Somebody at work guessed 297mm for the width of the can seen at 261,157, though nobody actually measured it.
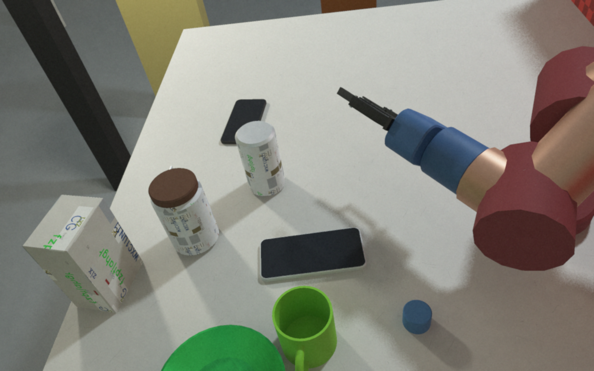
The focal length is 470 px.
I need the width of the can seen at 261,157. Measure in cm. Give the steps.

Distance from the camera ≈ 77.1 cm
Endpoints: (242, 162), (279, 154)
Apparent size = √((279 − 242)² + (162 − 154)²) = 38 px
Physical size = distance from the camera × apparent size / focal length = 77.1 × 38 / 470 = 6.2 cm
